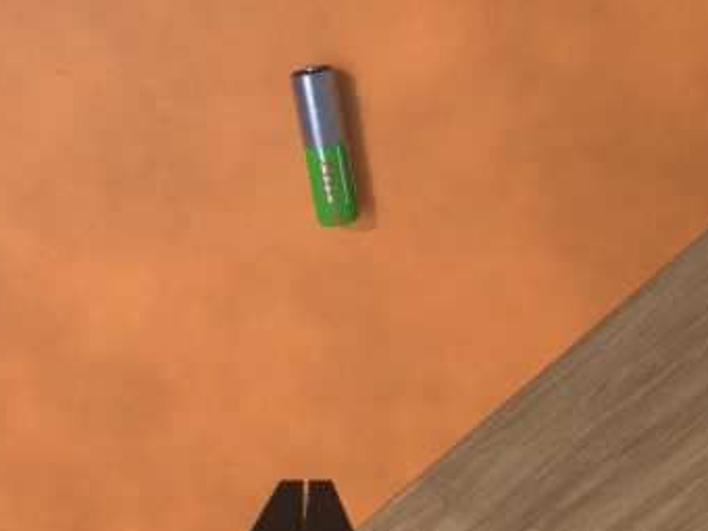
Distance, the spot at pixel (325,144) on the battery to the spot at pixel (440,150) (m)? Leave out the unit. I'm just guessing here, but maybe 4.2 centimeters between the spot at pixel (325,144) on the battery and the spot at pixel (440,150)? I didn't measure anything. 0.04
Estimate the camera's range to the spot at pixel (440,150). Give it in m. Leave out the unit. 0.267
